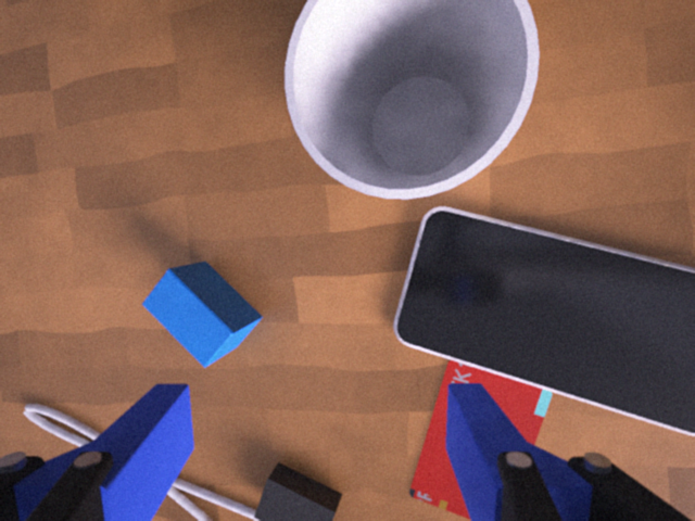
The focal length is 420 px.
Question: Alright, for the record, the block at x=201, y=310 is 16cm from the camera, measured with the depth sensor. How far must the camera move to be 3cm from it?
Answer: 13cm.

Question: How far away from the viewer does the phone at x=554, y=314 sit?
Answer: ~15.1cm.

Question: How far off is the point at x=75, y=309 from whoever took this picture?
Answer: ~20.7cm.

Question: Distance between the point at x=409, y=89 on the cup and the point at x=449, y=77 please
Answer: ~1.5cm.

